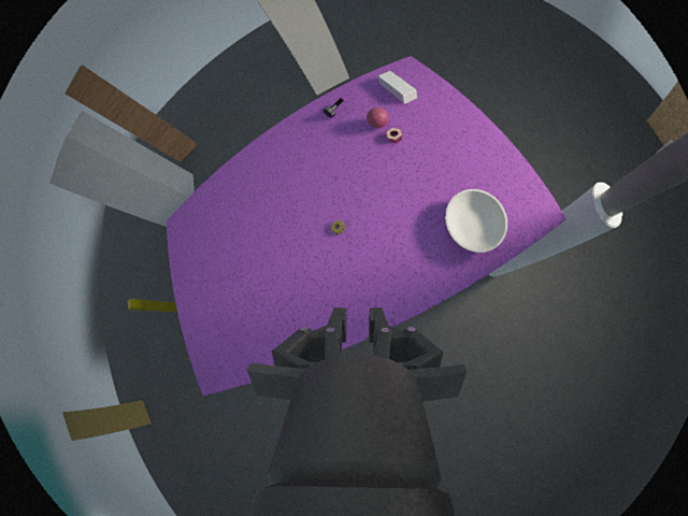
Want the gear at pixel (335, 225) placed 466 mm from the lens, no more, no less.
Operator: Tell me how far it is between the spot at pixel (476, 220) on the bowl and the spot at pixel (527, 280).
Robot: 941 mm
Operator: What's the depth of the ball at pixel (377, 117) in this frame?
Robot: 372 mm
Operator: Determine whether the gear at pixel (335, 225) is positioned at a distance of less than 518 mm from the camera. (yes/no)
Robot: Yes
